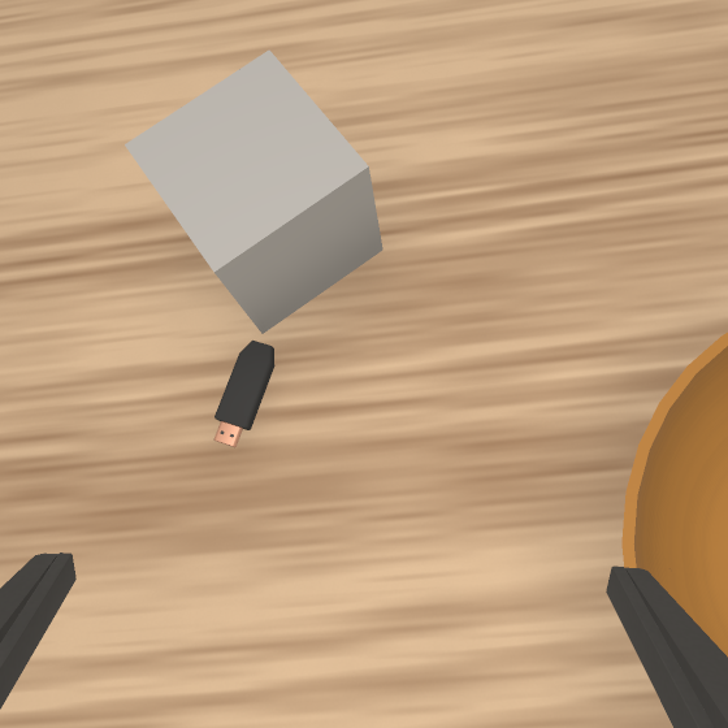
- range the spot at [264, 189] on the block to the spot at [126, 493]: 11 centimeters.
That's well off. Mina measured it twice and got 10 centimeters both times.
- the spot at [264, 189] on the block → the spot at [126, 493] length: 10 centimeters.
